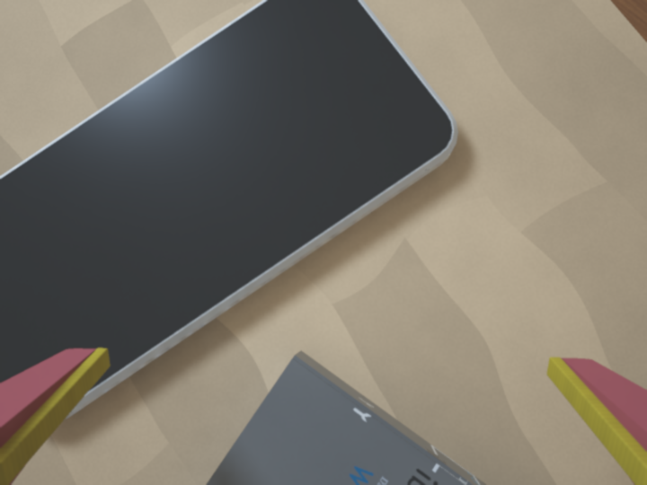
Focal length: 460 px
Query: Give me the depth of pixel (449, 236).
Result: approximately 138 mm
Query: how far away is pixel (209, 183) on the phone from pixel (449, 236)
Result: approximately 74 mm
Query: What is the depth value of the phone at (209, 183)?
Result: approximately 138 mm
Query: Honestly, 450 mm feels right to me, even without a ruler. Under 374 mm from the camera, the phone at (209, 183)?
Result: yes
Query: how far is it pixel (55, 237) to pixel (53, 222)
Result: approximately 5 mm
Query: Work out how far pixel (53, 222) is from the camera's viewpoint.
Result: approximately 140 mm
